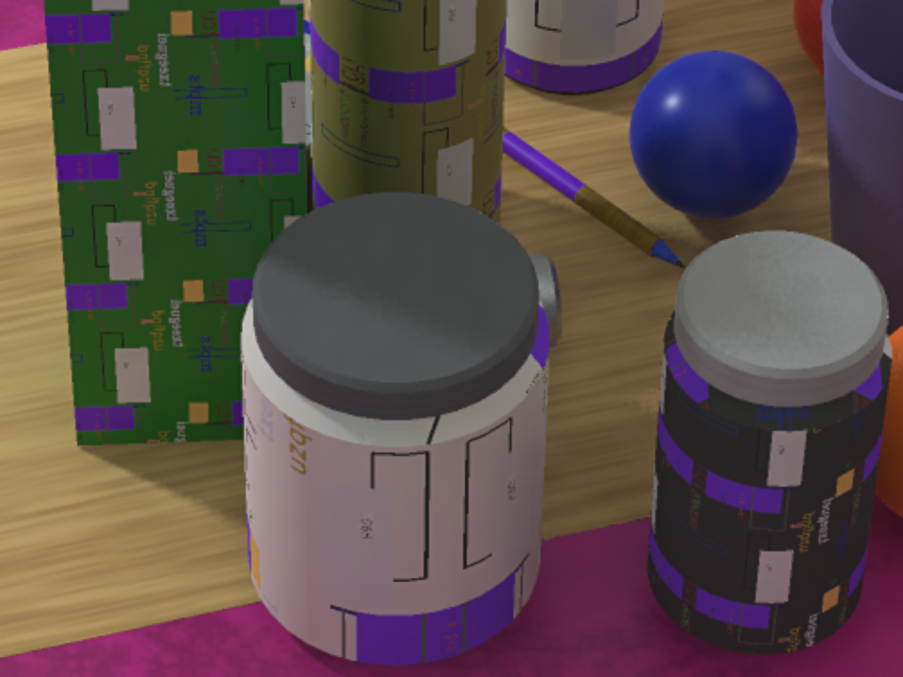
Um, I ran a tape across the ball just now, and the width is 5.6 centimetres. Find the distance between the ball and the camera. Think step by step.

Real span ~ 5.6 cm (from the question)
Opposite edges: (653, 194), (771, 76)
Span in pixels = sqrt((771 - 653)**2 + (194 - 76)**2) = 167 px
Focal length ~ 3610 px
Depth = focal length * real span / span in pixels = 3610 * 5.6 / 167 = 121.1 cm
